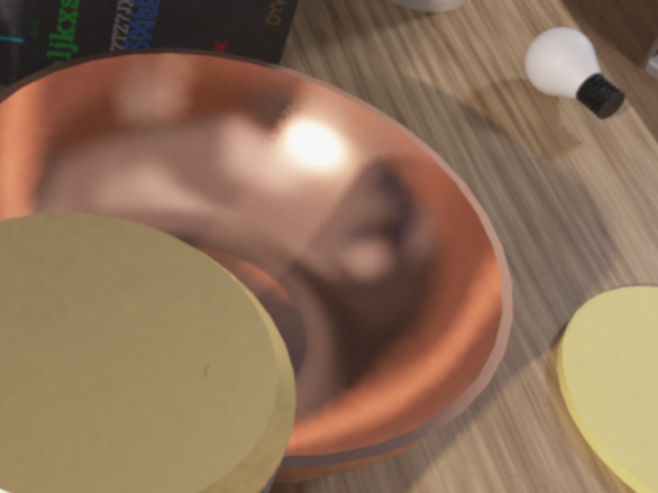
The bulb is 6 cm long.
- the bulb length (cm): 6
